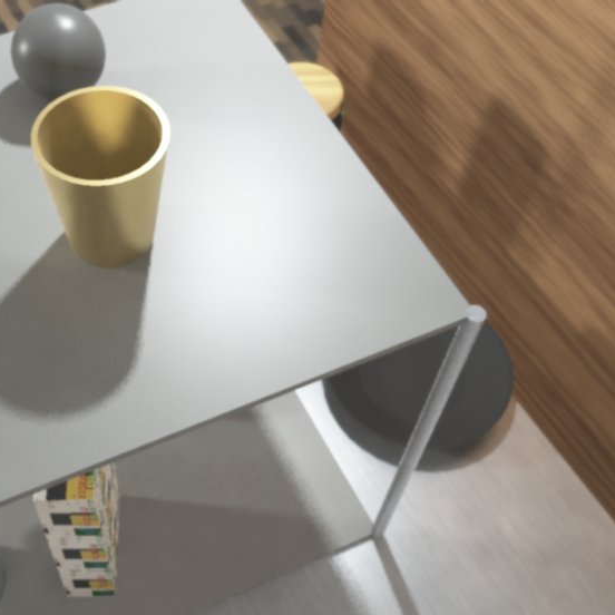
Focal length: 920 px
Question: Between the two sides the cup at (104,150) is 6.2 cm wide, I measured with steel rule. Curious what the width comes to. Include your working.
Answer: True span = 6.2 cm (your figure)
Answer: 6.2 cm
